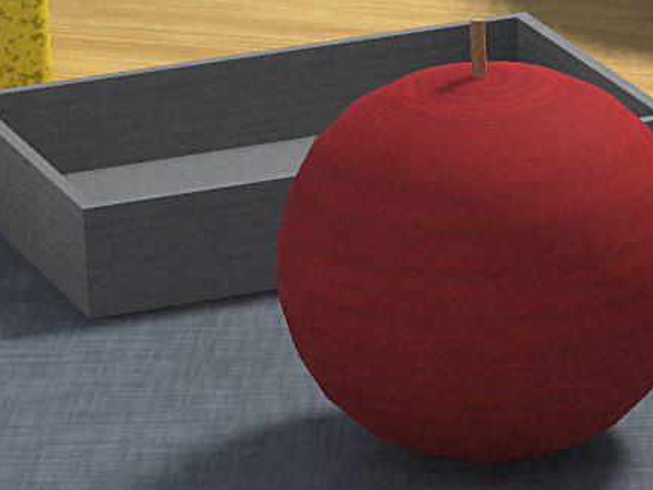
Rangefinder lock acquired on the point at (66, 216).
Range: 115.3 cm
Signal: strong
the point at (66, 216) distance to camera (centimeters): 115.3
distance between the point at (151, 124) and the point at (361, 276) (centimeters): 19.5
